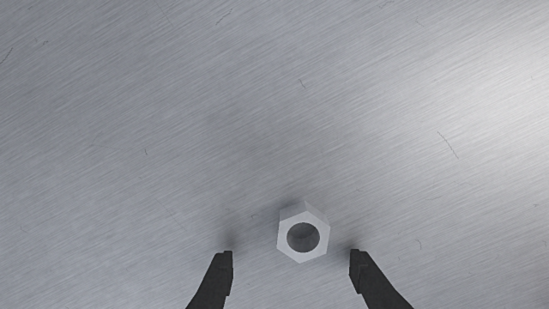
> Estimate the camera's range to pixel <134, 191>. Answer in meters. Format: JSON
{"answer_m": 0.136}
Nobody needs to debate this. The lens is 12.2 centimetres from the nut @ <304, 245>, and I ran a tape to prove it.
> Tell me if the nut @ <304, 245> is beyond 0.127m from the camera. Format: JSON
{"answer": false}
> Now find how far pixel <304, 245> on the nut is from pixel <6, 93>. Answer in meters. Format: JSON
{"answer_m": 0.159}
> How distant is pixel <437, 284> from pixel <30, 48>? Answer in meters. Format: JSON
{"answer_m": 0.231}
